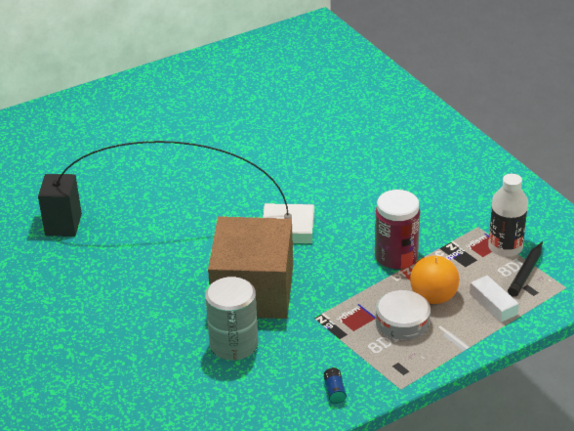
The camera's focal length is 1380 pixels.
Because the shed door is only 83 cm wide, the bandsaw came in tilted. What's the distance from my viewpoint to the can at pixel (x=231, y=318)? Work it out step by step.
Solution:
Real size ≈ 12.5 cm
Edge pixels: (229, 278), (234, 360)
Size in pixels = sqrt((234 - 229)^2 + (360 - 278)^2) = 82 px
Distance from the camera = focal length * real size / size in pixels = 1380 * 12.5 / 82 = 210.4 cm
